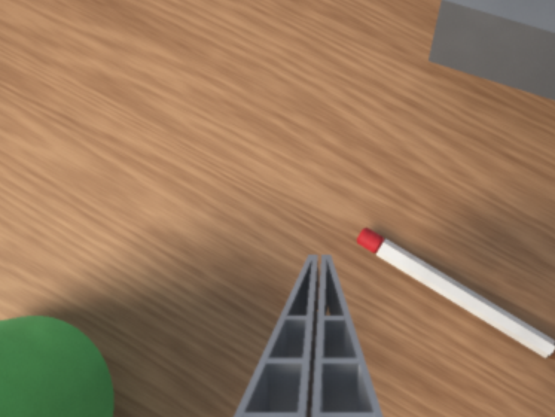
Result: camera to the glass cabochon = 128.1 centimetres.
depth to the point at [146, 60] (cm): 22.1
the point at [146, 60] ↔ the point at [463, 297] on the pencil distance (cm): 15.5
